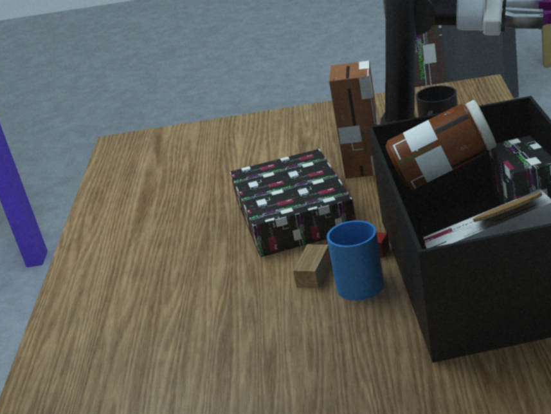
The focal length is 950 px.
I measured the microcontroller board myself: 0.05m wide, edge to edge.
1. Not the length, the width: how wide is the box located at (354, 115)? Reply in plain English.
Somewhere near 0.07m.
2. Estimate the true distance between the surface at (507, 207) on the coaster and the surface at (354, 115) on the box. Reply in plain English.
~0.49m
